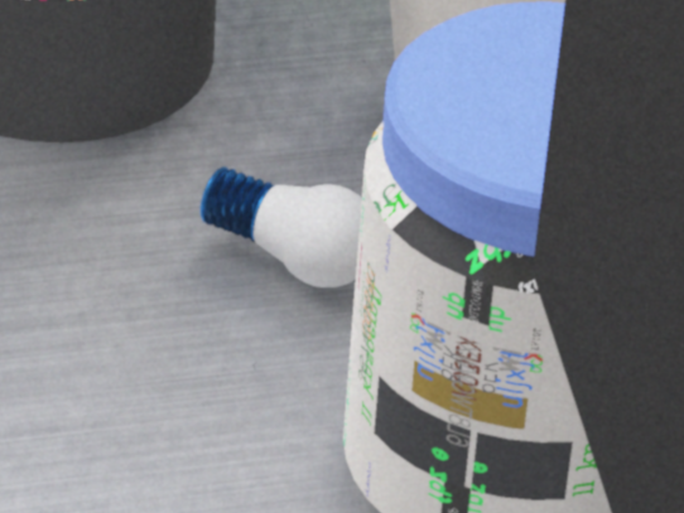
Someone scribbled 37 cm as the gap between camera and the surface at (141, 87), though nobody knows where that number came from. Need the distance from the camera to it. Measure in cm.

78.5 cm

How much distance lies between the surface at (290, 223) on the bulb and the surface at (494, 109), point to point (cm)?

10.6 cm

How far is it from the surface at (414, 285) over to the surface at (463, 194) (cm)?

2.6 cm

